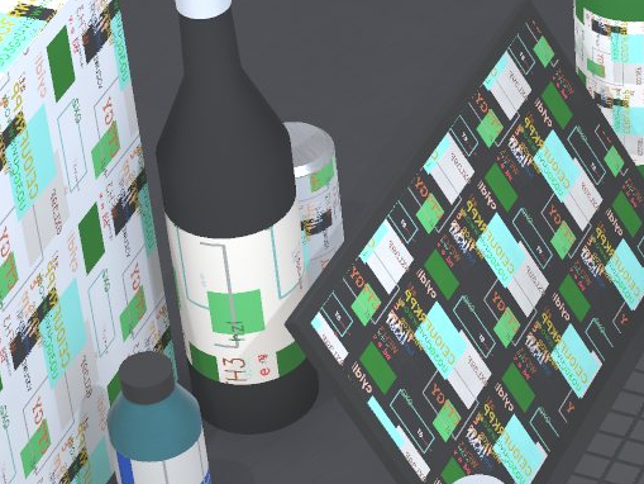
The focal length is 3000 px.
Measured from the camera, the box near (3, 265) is 158 centimeters away.
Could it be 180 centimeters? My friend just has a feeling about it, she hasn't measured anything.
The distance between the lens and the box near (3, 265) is 158 centimeters.
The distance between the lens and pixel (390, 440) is 162 centimeters.
